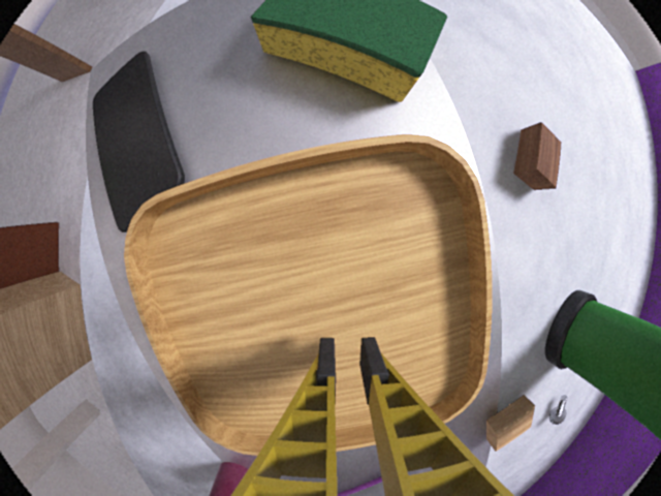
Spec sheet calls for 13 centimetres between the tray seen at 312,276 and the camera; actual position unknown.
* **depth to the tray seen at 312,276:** 15 centimetres
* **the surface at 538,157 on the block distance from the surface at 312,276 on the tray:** 18 centimetres
